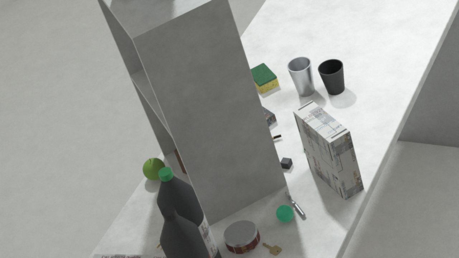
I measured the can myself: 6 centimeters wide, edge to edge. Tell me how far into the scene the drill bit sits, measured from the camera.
That's 164 centimeters.
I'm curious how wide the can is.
I'll go with the given 6 centimeters.
